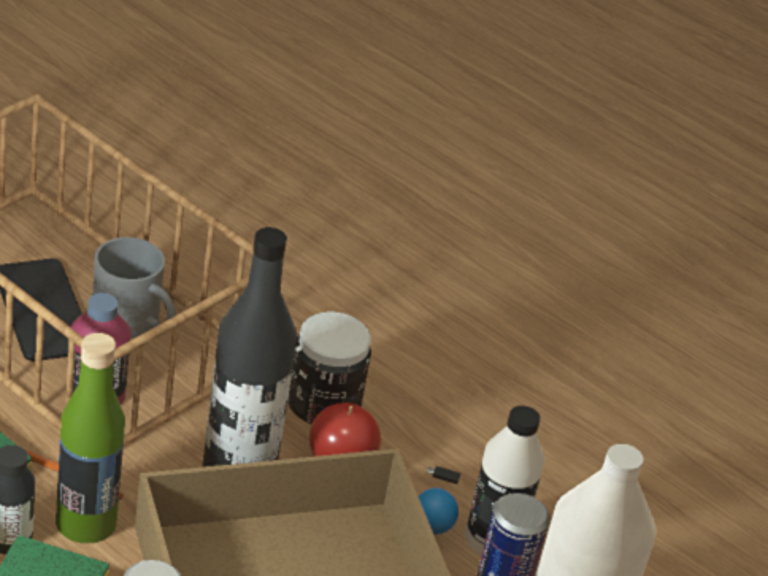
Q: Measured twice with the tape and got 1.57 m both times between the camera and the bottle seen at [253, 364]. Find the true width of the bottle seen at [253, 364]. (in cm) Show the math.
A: Distance = 157.0 cm (your figure)
Opposite edges: (216, 344), (293, 354)
Apparent span = √((293 - 216)² + (354 - 344)²) = 78 px
Focal length ≈ 2080 px
True span = distance · apparent span / focal length = 157.0 · 78 / 2080 = 5.9 cm
